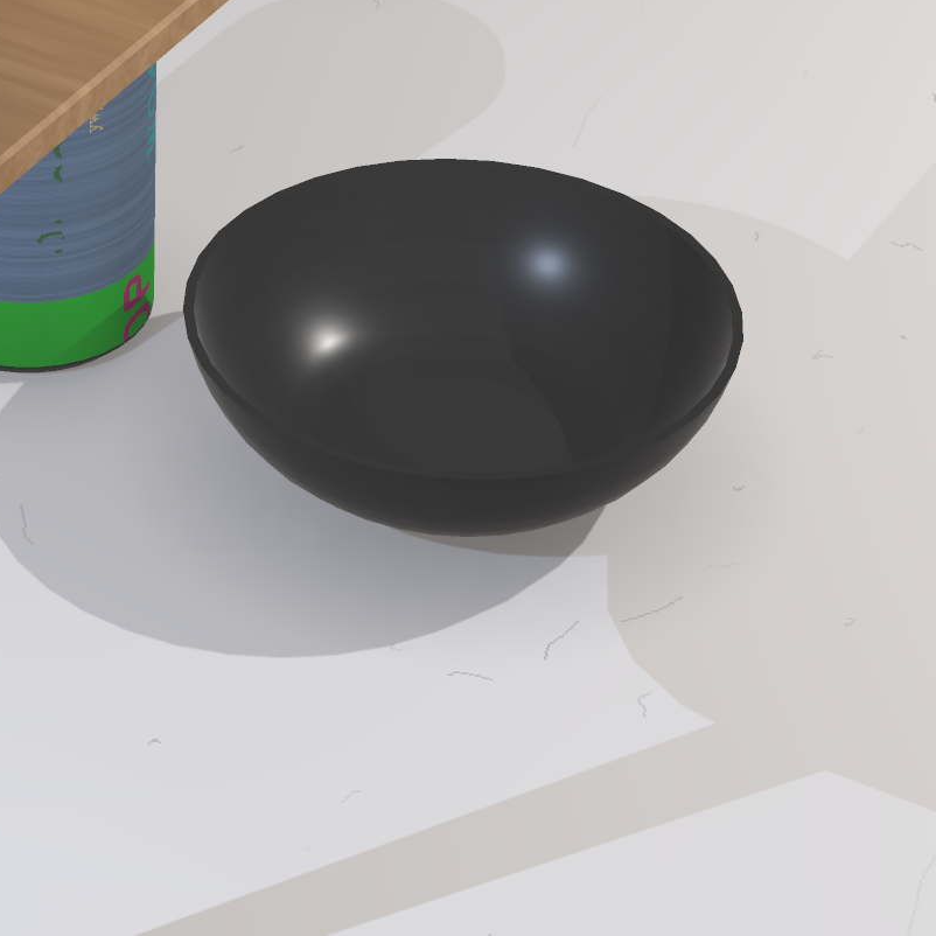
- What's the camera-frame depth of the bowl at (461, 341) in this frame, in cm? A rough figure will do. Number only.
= 128
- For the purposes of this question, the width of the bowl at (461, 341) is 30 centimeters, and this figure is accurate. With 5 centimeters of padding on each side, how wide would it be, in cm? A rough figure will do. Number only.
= 40
